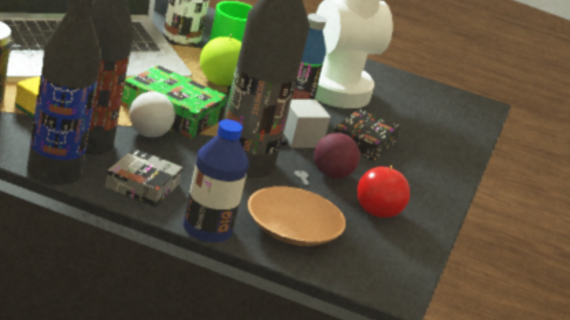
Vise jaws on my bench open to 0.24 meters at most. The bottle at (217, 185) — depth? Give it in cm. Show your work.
True span ≈ 6.5 cm
Edge pixels: (193, 175), (242, 186)
Span in the image = √((242 − 193)² + (186 − 175)²) = 50 px
Focal length ≈ 1310 px
Distance from the camera = focal length × true span ÷ span in the image = 1310 × 6.5 ÷ 50 = 170.3 cm
